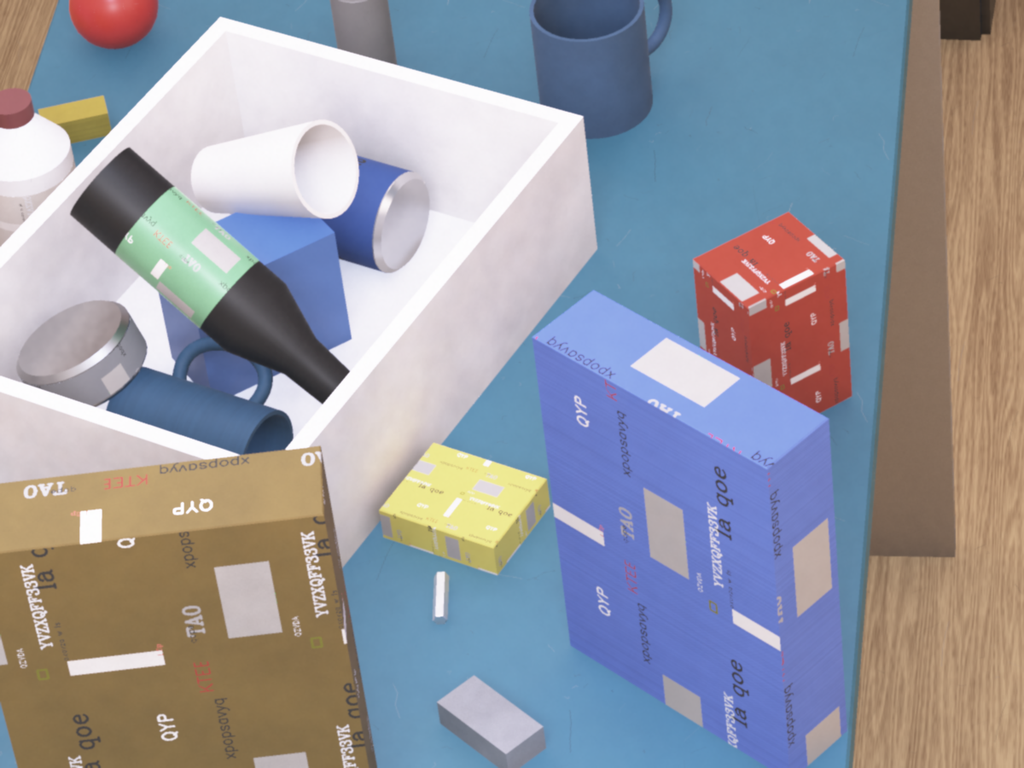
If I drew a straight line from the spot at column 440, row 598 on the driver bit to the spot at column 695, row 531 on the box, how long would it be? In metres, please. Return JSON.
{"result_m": 0.27}
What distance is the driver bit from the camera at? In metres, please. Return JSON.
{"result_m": 2.57}
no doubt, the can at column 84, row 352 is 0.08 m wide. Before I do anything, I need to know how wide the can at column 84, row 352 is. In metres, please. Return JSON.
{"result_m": 0.08}
